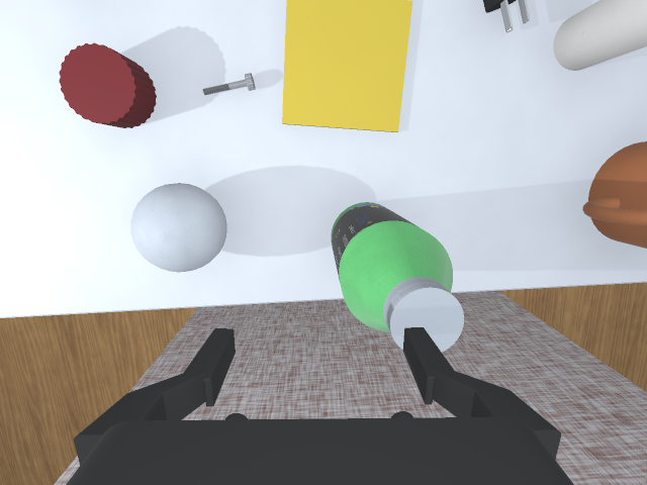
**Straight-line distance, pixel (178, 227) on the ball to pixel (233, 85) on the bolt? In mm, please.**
approximately 118 millimetres

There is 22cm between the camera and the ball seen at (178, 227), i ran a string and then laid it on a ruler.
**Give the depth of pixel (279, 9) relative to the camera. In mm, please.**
approximately 249 millimetres

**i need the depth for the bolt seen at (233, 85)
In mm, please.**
approximately 253 millimetres

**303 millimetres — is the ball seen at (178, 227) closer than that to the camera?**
yes

